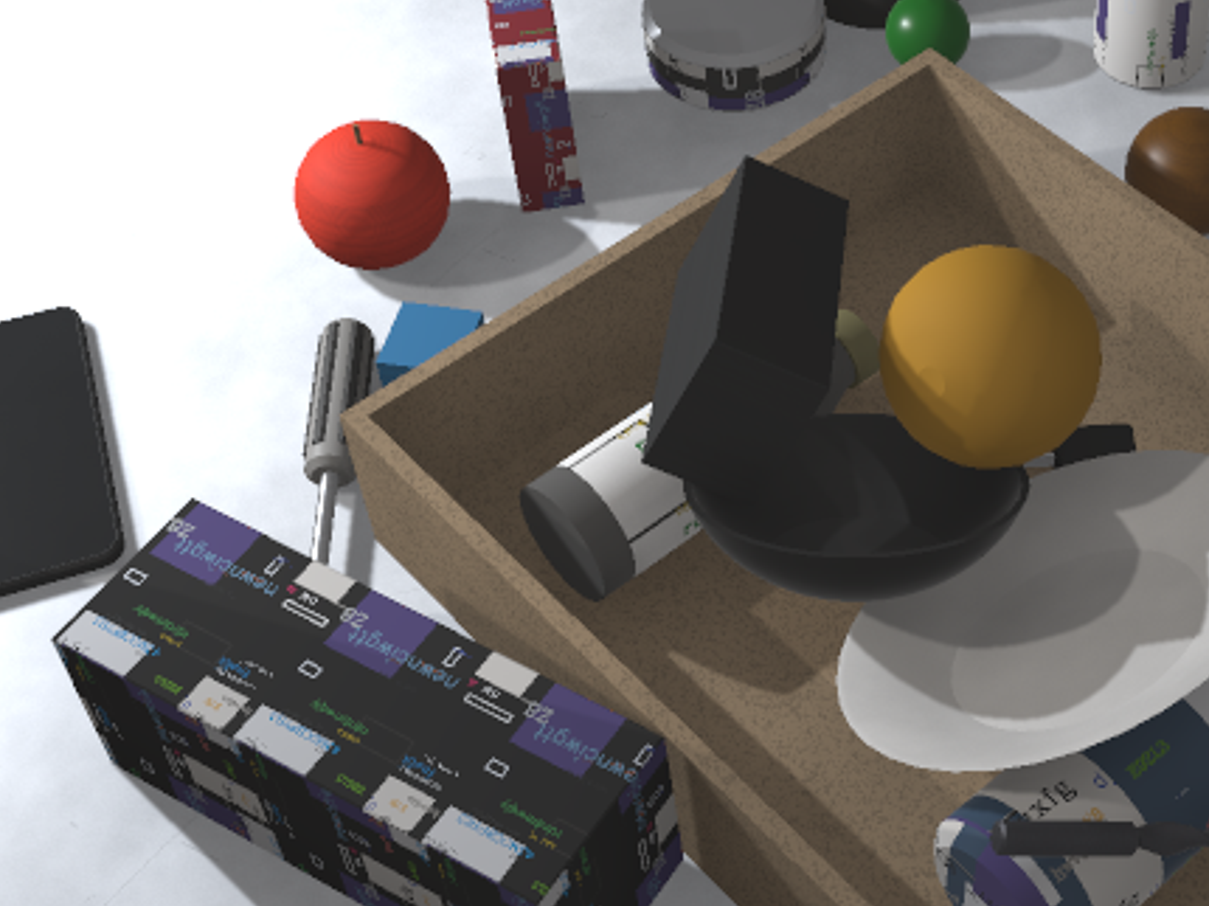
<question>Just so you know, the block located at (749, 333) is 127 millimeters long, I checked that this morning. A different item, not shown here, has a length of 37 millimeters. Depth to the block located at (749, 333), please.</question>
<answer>799 millimeters</answer>
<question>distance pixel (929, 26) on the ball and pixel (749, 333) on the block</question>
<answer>309 millimeters</answer>
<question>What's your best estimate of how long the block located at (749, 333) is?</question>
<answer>127 millimeters</answer>
